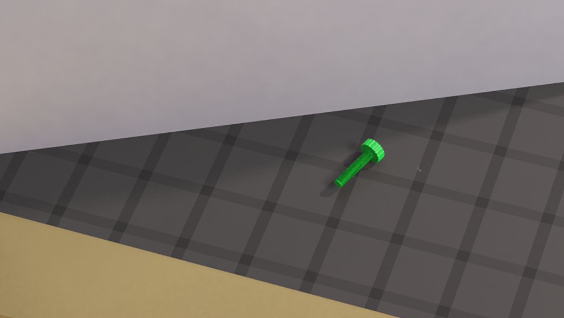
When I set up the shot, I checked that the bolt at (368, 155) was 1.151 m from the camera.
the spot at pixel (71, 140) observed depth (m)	1.177
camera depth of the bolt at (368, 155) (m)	1.151
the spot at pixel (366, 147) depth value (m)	1.152
